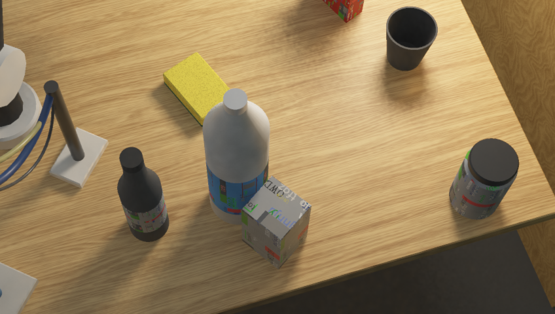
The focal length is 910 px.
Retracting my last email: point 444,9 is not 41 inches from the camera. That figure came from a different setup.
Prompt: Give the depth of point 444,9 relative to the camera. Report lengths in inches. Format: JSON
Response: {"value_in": 61.2}

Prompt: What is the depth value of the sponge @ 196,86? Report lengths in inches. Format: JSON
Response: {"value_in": 56.8}

